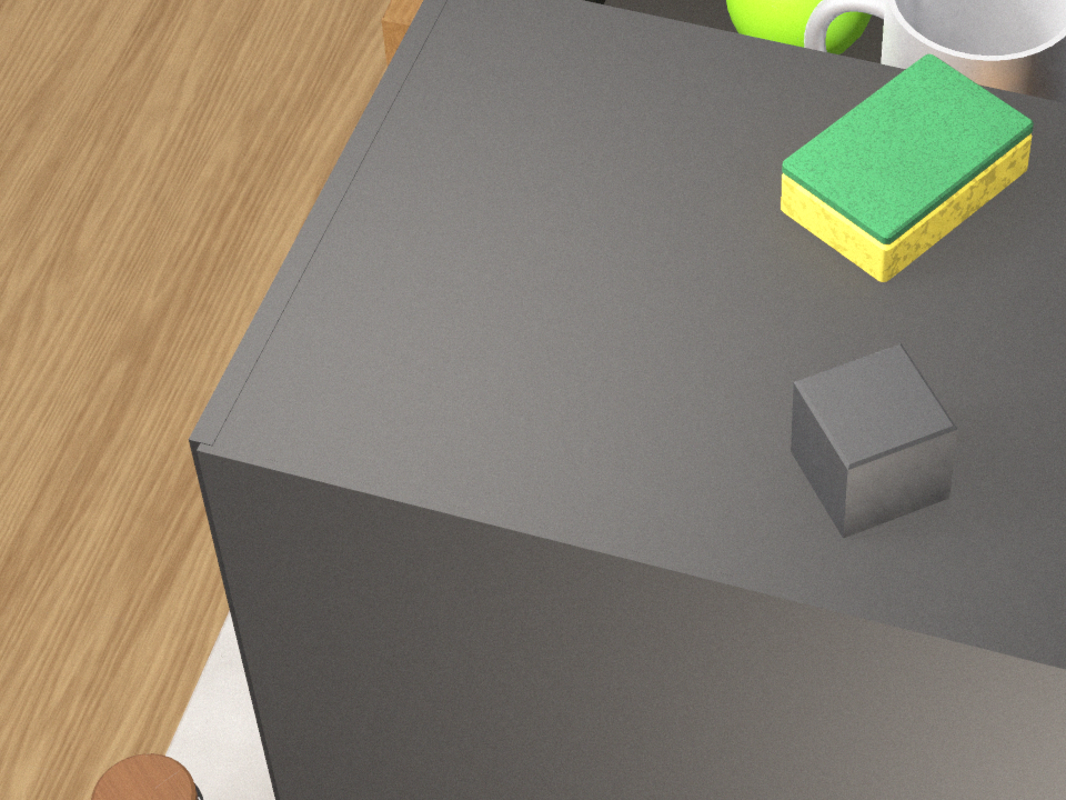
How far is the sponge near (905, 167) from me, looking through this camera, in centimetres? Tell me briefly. 105.6cm or so.
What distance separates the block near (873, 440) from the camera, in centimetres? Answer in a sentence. Its depth is about 95.4cm.
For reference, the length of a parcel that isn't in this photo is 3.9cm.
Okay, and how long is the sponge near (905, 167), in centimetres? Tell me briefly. Around 9.2cm long.
